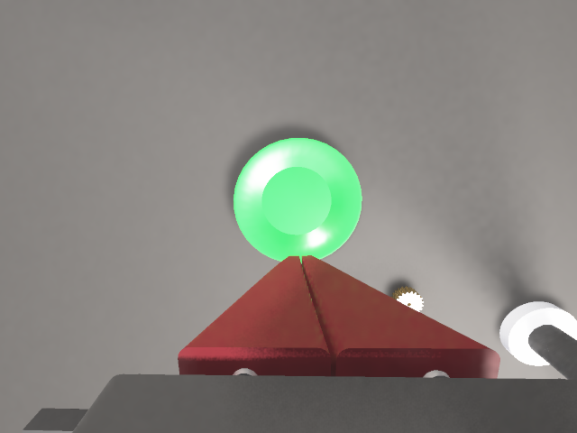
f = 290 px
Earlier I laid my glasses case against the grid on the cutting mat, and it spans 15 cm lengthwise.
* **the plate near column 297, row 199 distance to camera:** 39.5 cm
